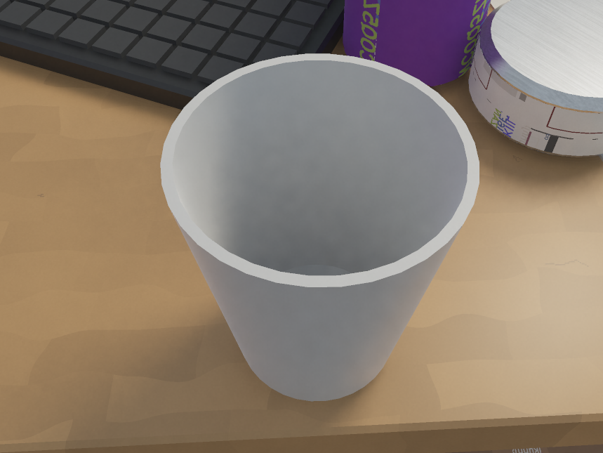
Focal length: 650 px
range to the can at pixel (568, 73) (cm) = 27
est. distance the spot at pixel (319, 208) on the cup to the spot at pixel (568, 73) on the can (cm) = 13
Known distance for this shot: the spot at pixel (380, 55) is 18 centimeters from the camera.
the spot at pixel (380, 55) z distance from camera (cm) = 18
